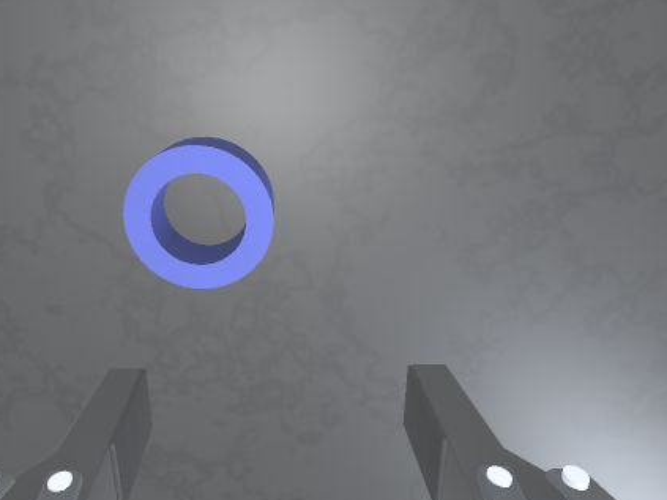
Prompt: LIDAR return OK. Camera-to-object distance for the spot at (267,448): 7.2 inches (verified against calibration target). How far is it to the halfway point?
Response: 3.6 inches.

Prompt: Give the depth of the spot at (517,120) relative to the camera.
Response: Around 5.8 inches.

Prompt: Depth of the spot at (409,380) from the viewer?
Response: Around 4.7 inches.

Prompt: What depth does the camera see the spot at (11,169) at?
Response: Around 5.3 inches.

